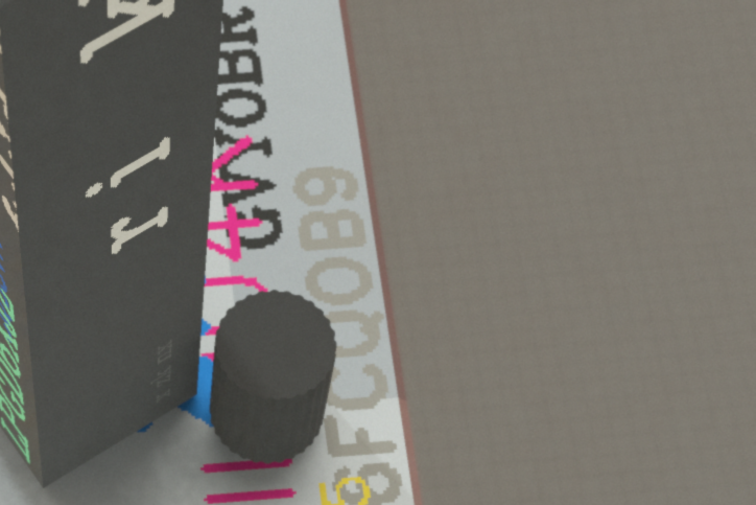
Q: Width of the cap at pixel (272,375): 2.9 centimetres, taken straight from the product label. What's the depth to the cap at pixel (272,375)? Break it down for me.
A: Physical size = 2.9 cm (your figure)
Edge pixels: (212, 370), (330, 382)
Apparent size = √((330 - 212)² + (382 - 370)²) = 119 px
Focal length ≈ 2170 px
Depth = focal length × physical size / apparent size = 2170 × 2.9 / 119 = 52.9 cm
